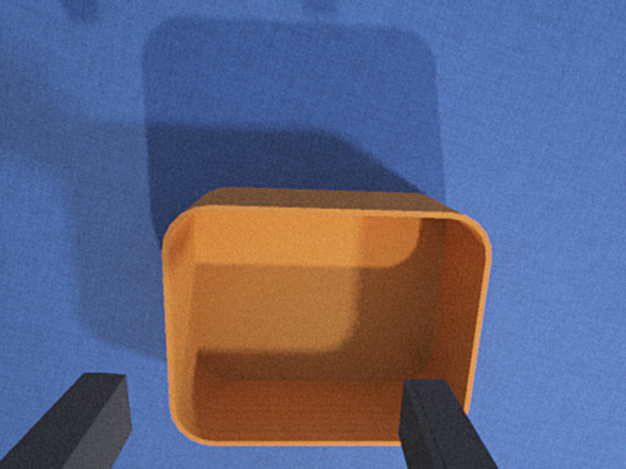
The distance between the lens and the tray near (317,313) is 19.9 centimeters.
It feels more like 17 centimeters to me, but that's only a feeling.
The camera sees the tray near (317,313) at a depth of 19.9 centimeters.
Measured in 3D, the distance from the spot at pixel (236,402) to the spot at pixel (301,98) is 13.5 centimeters.
